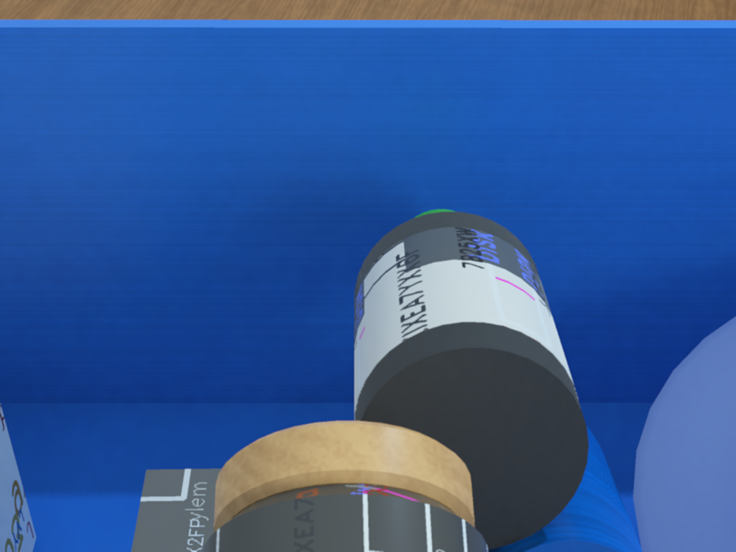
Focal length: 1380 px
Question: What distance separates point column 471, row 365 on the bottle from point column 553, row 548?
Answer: 5.5 centimetres

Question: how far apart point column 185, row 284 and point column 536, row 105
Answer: 15.1 centimetres

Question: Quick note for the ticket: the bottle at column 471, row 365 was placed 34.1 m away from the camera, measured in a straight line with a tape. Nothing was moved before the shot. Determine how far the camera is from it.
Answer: I think there's been a mix-up: it looks like 34.1 centimetres, not 34.1 m.

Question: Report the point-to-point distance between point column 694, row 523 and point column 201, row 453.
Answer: 20.9 centimetres

